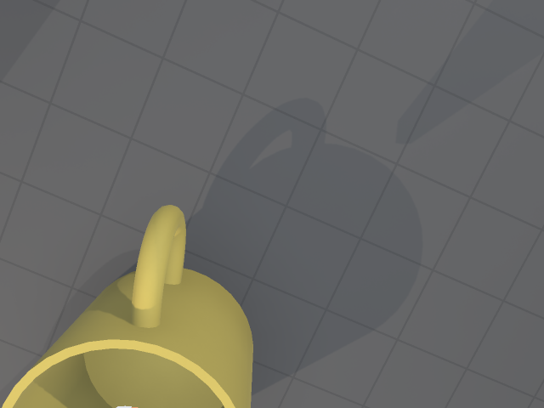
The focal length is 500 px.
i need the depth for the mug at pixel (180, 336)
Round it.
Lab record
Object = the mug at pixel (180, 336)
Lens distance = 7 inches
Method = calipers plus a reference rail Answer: 7 inches
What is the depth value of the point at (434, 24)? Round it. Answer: Approximately 9 inches
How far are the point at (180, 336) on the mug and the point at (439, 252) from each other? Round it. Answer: Approximately 5 inches
